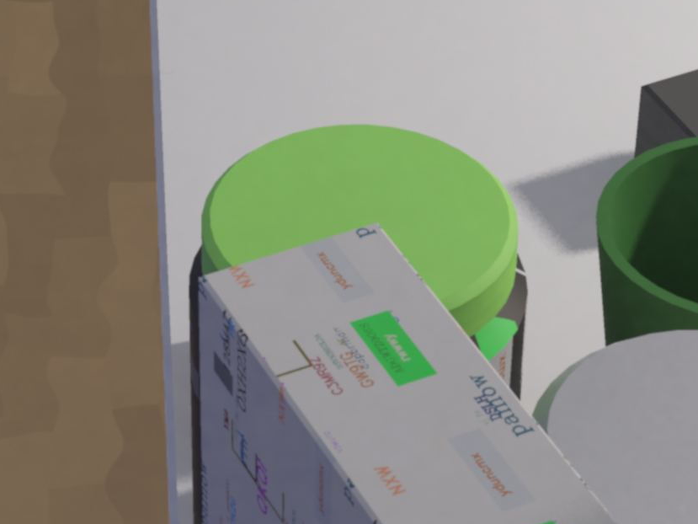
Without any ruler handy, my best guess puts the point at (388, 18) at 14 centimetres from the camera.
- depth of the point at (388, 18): 94 centimetres
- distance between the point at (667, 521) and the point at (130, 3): 160 centimetres
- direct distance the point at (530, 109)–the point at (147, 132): 119 centimetres
